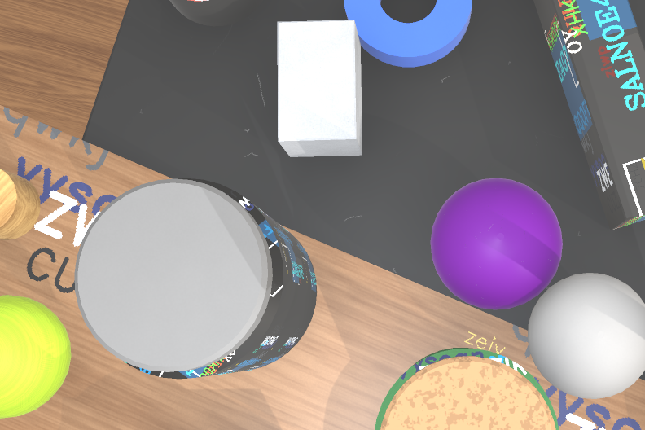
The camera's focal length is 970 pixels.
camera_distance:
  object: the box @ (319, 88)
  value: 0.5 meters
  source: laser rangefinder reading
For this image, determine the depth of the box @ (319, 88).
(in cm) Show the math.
Distance from the camera = 50.0 cm (your figure)
Answer: 50.0 cm
